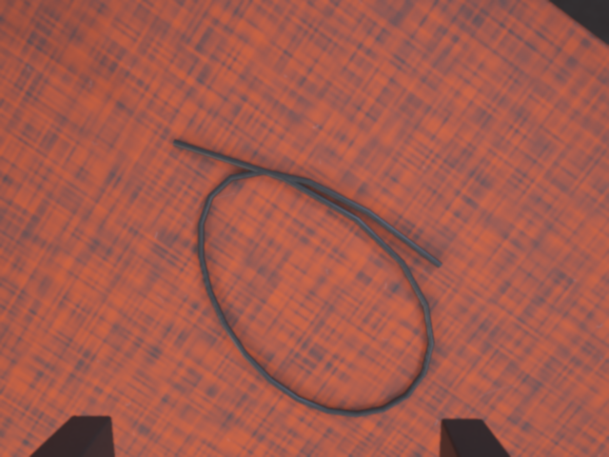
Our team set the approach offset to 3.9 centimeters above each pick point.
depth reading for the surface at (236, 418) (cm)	30.7
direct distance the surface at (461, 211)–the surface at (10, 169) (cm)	27.4
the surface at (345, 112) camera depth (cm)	27.8
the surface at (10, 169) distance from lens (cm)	28.7
